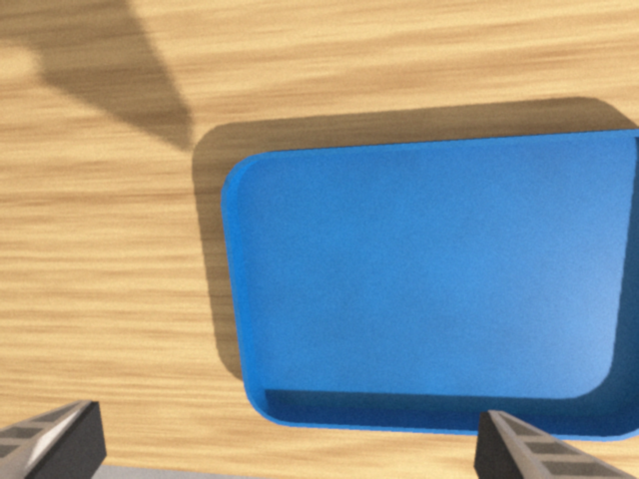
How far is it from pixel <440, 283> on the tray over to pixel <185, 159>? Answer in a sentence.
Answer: It comes to 0.133 metres.
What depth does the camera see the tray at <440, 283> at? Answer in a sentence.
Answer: It's roughly 0.191 metres from the lens.
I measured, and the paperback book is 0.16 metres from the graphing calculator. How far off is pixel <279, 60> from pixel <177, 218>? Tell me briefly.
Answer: Close to 0.089 metres.
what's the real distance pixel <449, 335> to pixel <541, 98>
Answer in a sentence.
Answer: I'd say 0.11 metres.
